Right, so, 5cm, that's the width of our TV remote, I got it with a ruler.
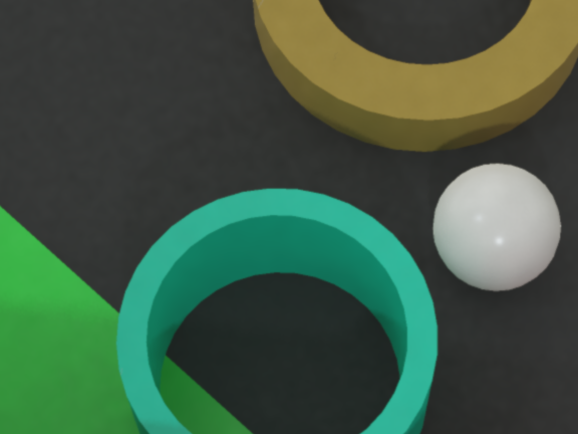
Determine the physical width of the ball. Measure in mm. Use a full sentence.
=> The width across the ball works out to 39 millimeters.
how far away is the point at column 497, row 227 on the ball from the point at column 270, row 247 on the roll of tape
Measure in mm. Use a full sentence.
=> The straight-line distance between the point at column 270, row 247 on the roll of tape and the point at column 497, row 227 on the ball is 71 millimeters.
